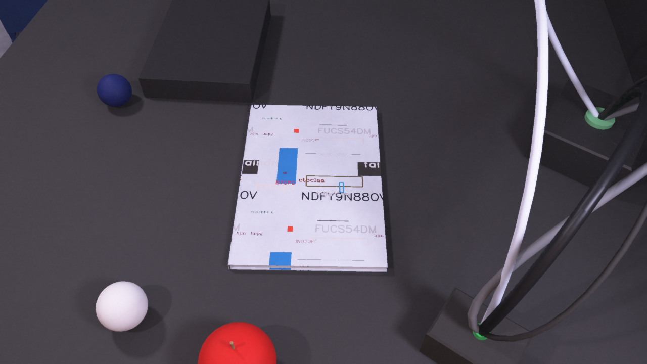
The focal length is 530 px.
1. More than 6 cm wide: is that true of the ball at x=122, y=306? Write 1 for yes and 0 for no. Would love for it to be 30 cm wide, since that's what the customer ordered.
0
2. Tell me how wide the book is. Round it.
15 cm
